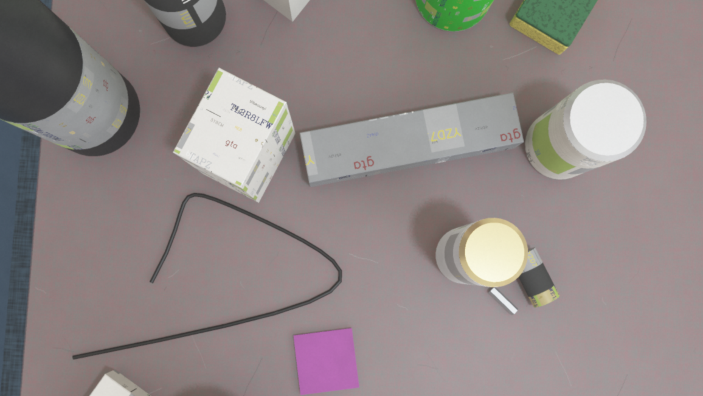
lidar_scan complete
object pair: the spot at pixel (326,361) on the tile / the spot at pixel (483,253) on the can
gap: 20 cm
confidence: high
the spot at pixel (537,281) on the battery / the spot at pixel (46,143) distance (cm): 47.6
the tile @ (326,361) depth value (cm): 64.6
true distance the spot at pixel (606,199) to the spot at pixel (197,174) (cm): 38.7
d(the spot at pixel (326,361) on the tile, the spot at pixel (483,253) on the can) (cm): 20
